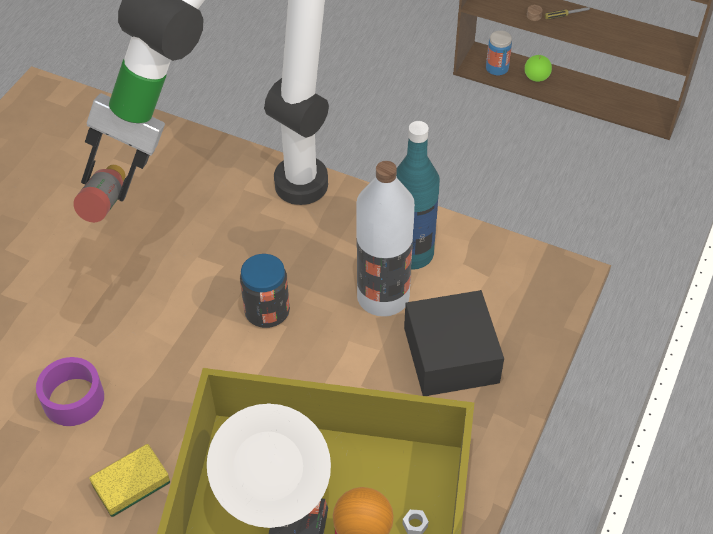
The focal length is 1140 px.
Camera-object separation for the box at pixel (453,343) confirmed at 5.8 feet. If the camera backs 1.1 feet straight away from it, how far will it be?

It works out to 6.9 feet.

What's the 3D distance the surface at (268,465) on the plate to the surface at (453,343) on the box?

Straight line: 1.2 feet.

